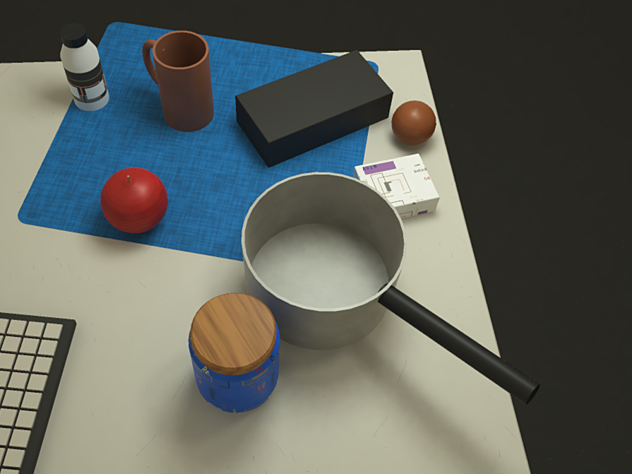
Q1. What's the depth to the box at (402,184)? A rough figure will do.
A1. 34 inches

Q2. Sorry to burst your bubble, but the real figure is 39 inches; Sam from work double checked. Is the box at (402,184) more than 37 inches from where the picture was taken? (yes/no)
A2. yes

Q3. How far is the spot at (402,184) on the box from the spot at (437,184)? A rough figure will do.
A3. 3 inches

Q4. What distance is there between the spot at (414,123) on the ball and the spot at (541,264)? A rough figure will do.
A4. 37 inches

